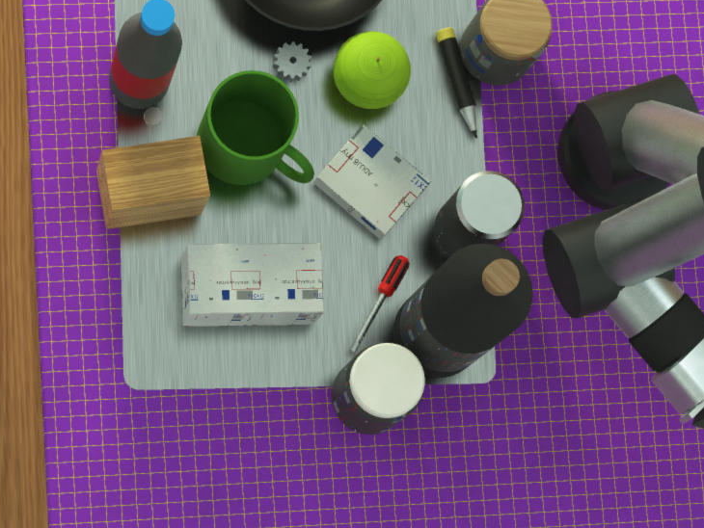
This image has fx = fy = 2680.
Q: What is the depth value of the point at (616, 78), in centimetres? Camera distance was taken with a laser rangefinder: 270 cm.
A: 270
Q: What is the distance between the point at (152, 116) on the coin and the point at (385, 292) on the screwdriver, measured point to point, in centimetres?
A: 29
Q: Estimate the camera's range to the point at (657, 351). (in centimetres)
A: 252
